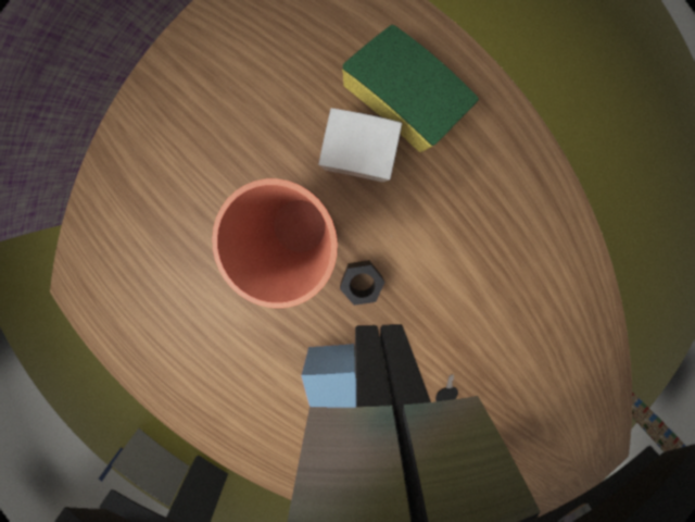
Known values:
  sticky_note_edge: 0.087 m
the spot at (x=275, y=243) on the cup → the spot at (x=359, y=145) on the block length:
0.102 m
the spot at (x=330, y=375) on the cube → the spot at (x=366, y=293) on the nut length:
0.076 m
